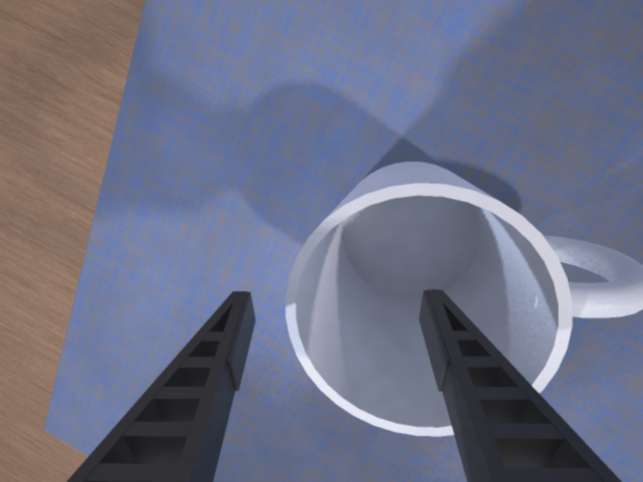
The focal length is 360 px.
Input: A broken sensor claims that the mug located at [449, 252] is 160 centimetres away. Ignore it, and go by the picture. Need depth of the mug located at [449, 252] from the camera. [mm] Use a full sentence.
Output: The camera depth at the mug located at [449, 252] is 183 millimeters.
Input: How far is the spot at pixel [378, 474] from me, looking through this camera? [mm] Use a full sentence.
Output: The spot at pixel [378, 474] has a depth from the camera of 232 millimeters.
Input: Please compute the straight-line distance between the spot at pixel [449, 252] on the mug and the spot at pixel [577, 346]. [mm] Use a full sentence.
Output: Taking depth into account, the spot at pixel [449, 252] on the mug and the spot at pixel [577, 346] are 82 millimeters apart.
